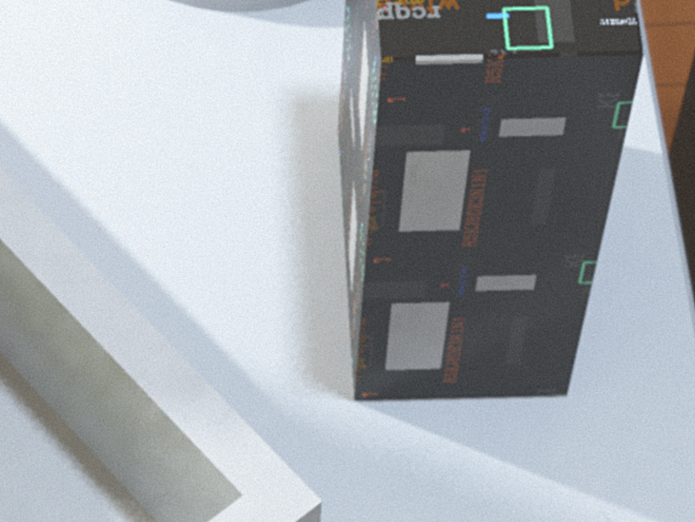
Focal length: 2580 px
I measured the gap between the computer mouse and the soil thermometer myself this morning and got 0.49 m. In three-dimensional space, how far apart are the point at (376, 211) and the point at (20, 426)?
0.137 m

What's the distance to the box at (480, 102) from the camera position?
0.619 m

